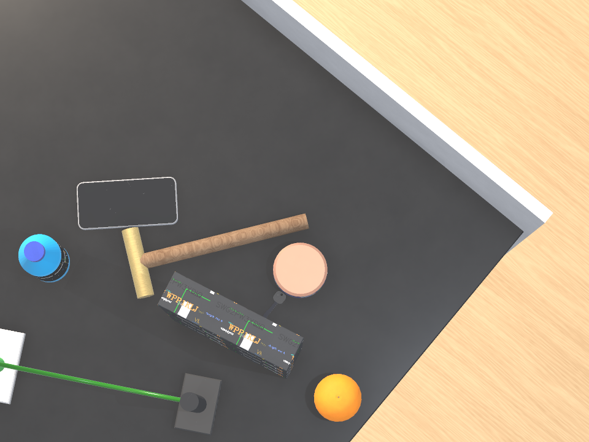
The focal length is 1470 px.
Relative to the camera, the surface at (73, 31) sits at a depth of 2.4 m.
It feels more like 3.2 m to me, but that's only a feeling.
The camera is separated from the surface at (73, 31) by 2.4 m.
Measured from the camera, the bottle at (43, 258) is 2.2 m away.
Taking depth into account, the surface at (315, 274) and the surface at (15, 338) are 0.5 m apart.
